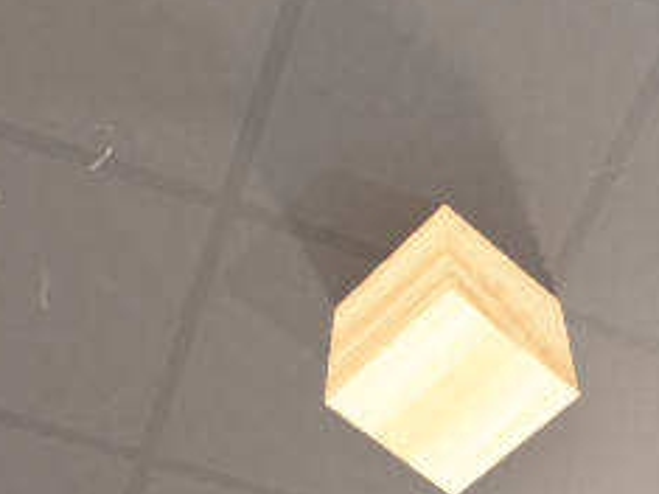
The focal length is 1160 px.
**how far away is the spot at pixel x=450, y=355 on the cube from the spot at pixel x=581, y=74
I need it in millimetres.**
around 48 millimetres

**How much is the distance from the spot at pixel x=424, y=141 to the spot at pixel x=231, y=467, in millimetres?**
around 76 millimetres

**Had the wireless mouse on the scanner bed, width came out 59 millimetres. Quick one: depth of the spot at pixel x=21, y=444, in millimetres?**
around 221 millimetres

